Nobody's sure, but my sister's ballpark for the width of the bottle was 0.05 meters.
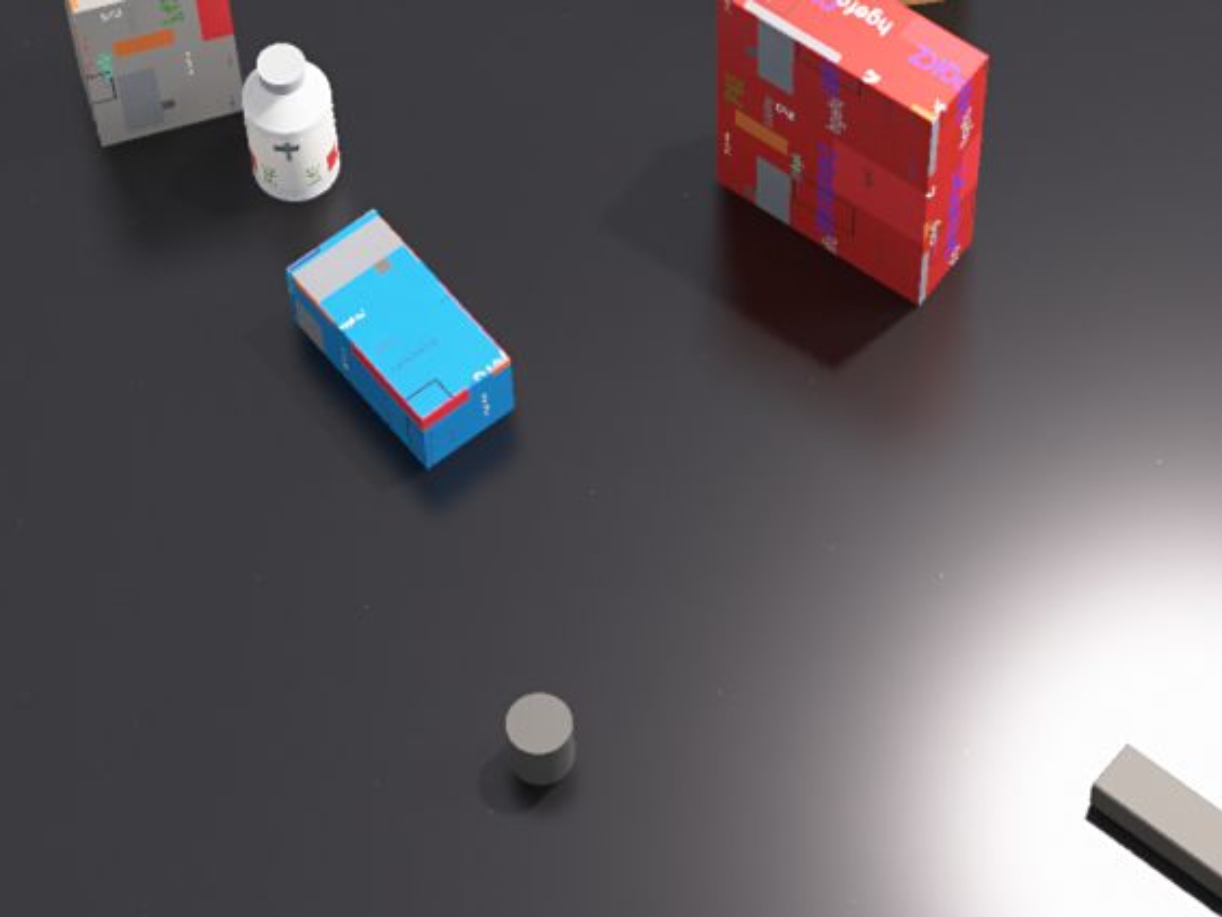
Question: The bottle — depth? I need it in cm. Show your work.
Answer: Real size: about 5.3 cm
Opposite edges: (248, 128), (331, 116)
Size in pixels = sqrt((331 - 248)^2 + (128 - 116)^2) = 84 px
Focal length: about 4660 px
Distance from the camera = focal length * real size / size in pixels = 4660 * 5.3 / 84 = 294.0 cm
